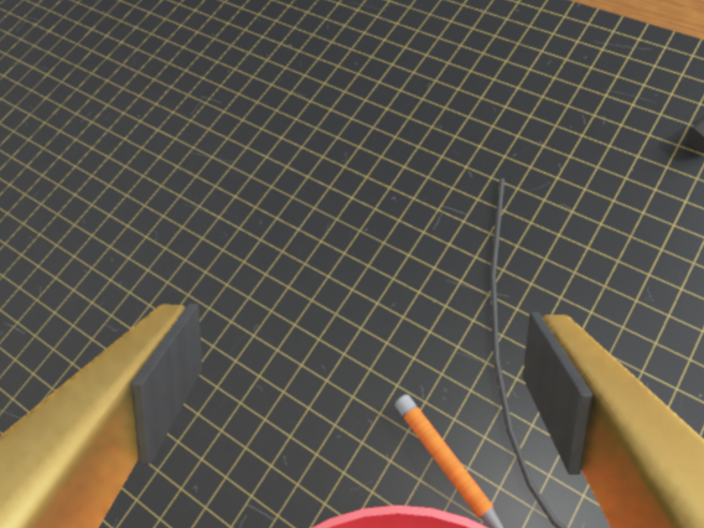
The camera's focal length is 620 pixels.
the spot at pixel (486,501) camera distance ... 30 centimeters
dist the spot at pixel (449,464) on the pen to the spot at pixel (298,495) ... 8 centimeters
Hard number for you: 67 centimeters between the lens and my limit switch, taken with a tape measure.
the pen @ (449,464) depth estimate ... 31 centimeters
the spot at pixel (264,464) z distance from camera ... 33 centimeters
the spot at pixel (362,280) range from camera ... 37 centimeters
